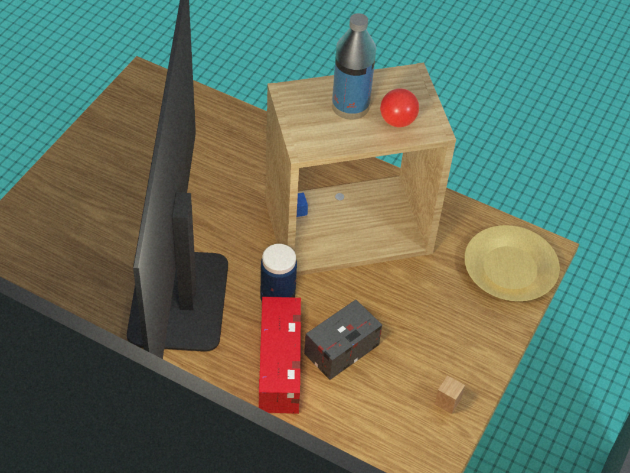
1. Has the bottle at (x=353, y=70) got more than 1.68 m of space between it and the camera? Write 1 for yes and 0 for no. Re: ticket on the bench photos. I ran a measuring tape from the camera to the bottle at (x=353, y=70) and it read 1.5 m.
0
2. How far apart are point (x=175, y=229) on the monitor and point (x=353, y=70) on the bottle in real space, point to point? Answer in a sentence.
The segment joining point (x=175, y=229) on the monitor and point (x=353, y=70) on the bottle has a length of 0.31 m.
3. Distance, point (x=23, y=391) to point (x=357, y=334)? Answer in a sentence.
Taking depth into account, point (x=23, y=391) and point (x=357, y=334) are 0.48 m apart.
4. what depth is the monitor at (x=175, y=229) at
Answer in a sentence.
The camera is separated from the monitor at (x=175, y=229) by 1.52 m.
